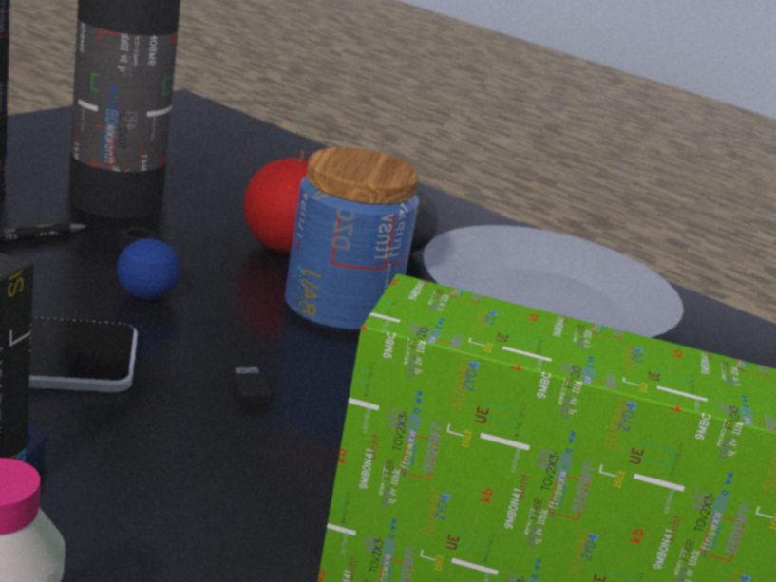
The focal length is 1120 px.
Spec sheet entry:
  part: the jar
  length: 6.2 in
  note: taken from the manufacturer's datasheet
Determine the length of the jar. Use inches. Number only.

6.2

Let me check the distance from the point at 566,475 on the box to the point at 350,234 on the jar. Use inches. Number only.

15.4

